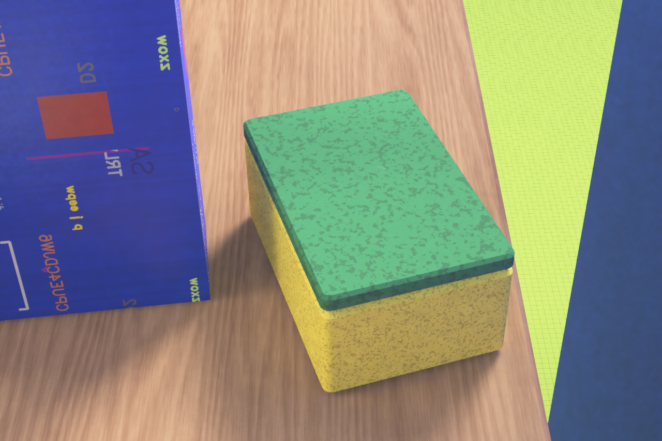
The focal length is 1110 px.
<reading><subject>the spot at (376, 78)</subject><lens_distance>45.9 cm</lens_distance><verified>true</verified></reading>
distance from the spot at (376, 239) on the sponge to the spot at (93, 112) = 8.8 cm
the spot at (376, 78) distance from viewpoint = 45.9 cm
